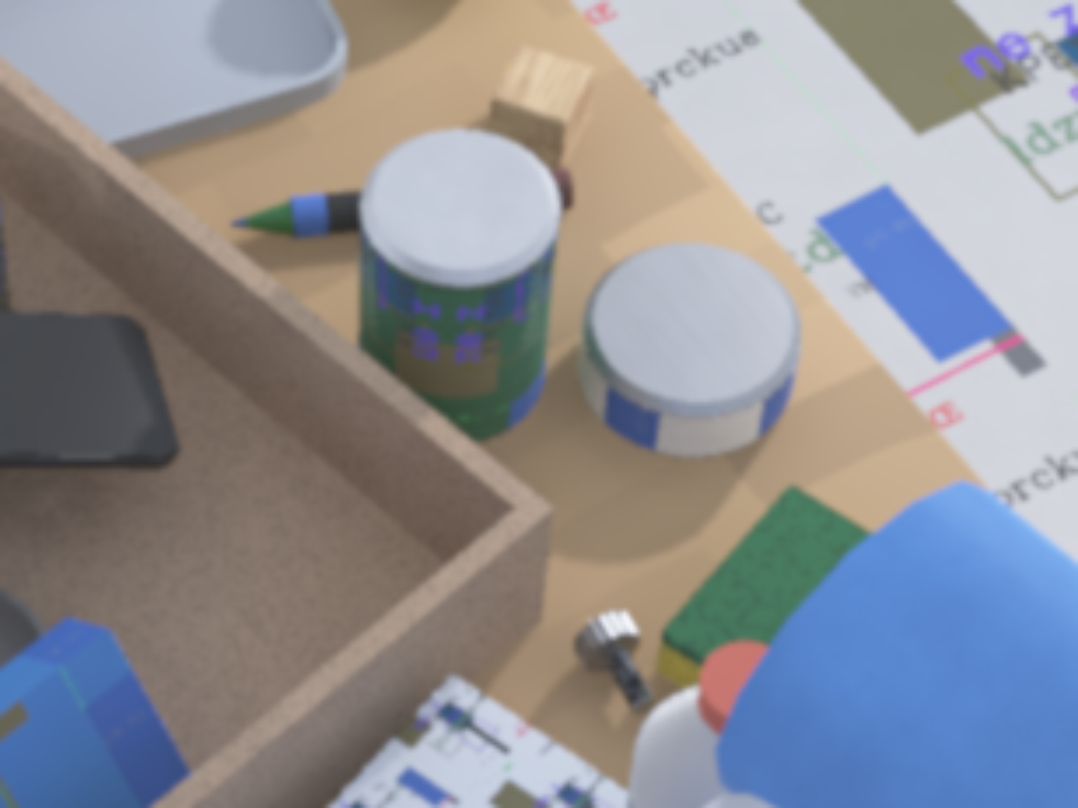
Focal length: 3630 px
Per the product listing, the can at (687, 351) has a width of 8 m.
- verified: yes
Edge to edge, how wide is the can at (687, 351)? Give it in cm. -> 8 m can't be right. It looks like about 8 cm.
